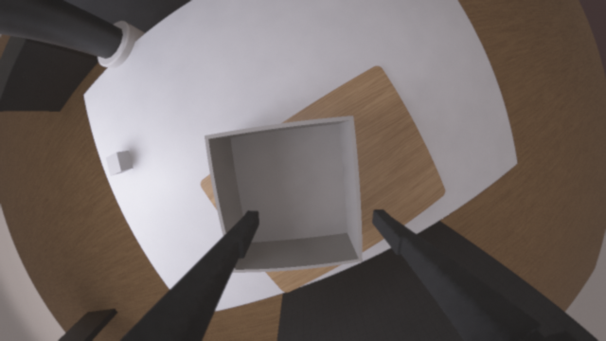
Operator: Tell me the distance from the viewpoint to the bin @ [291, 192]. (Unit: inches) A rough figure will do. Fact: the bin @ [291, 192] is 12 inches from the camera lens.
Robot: 12 inches
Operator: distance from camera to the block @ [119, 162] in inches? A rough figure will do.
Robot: 11 inches
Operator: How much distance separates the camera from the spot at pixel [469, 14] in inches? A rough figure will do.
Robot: 31 inches
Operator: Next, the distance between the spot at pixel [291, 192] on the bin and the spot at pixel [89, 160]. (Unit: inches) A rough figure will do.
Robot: 56 inches
